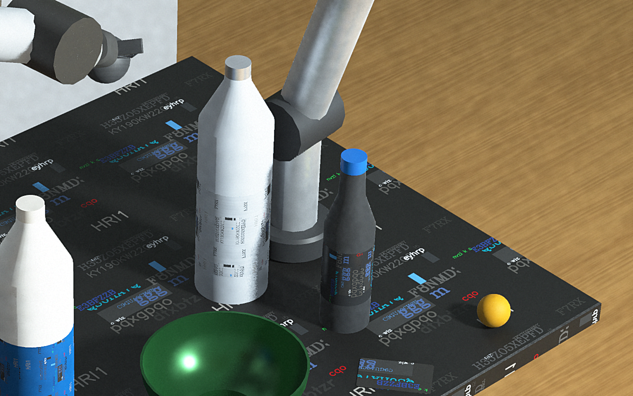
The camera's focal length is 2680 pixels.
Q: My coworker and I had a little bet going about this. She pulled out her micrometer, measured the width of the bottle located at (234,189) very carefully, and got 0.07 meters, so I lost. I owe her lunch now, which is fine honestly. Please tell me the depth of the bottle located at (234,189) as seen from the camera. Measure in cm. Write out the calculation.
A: True size ≈ 7.0 cm (given)
Endpoints: (197, 178), (271, 181)
Apparent size = √((271 - 197)² + (181 - 178)²) = 74 px
Distance from the camera = focal length · true size / apparent size = 2680 · 7.0 / 74 = 253.5 cm
